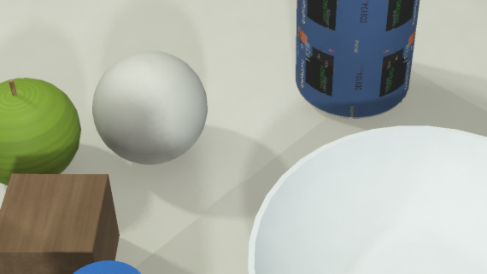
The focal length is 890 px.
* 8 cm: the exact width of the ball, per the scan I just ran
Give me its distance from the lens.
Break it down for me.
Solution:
Actual size = 8.0 cm (given)
Endpoints: (92, 107), (207, 107)
Size in pixels = 207 - 92 = 115 px
Distance from the camera = focal length * actual size / size in pixels = 890 * 8.0 / 115 = 61.9 cm
